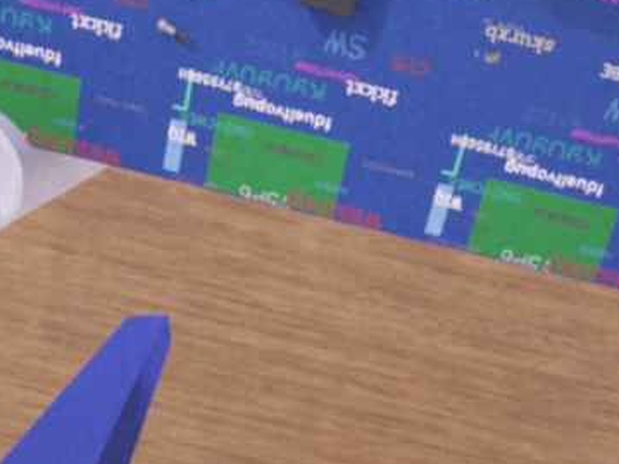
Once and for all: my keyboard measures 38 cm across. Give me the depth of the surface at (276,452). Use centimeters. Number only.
133.1
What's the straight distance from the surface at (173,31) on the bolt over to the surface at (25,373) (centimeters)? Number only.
112.4
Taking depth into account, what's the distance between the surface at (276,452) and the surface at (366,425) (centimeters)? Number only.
19.1
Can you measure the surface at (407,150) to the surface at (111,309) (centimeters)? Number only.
97.8
